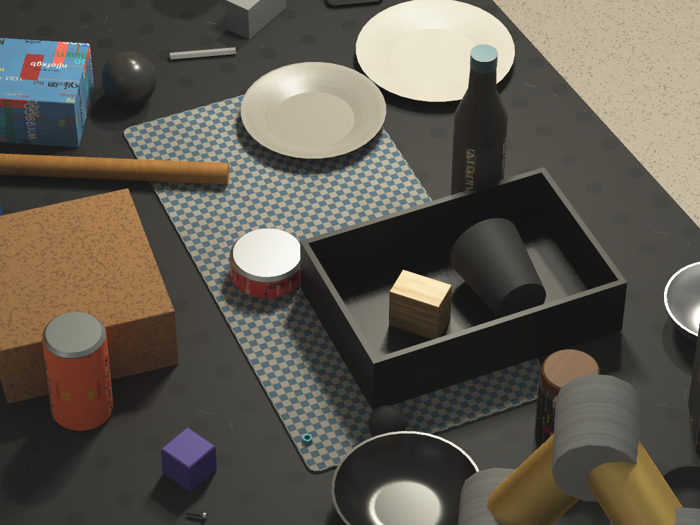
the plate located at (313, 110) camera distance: 9.9 ft
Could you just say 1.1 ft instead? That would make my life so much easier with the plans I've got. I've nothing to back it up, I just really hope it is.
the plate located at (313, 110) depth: 9.9 ft
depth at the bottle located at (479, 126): 9.1 ft
